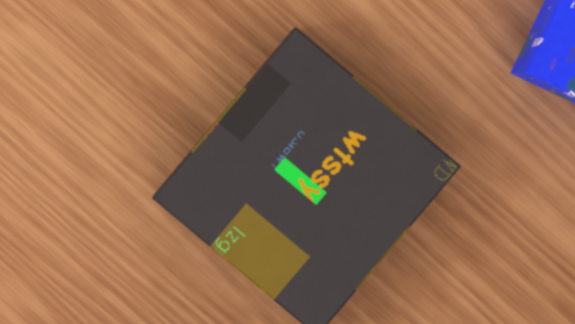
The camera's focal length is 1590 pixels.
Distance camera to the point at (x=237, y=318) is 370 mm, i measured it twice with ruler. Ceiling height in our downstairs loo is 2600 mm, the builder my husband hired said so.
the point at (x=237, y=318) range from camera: 370 mm
